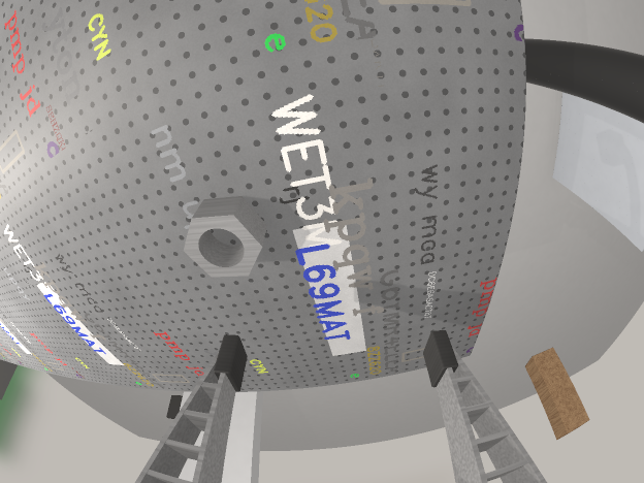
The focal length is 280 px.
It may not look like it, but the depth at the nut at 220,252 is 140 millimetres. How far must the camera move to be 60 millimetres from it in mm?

80 millimetres

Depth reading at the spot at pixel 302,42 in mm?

roughly 92 millimetres

